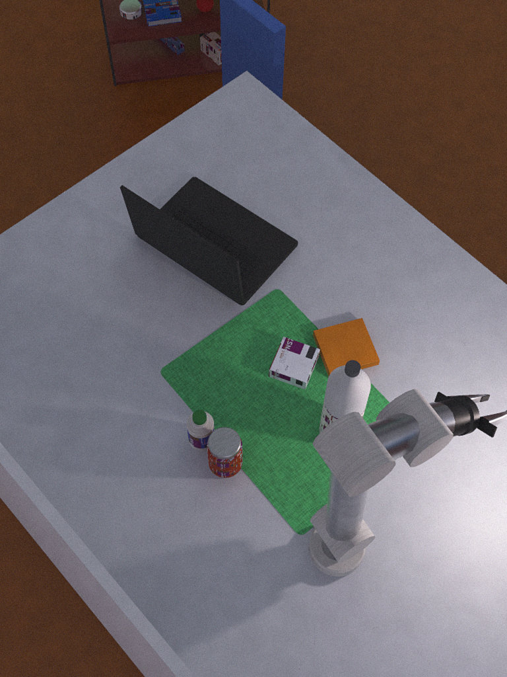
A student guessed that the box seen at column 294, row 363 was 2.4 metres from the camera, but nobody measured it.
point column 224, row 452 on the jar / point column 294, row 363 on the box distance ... 0.3 metres
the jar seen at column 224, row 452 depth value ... 1.91 metres
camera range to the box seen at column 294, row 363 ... 2.11 metres
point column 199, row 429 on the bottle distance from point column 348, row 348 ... 0.42 metres
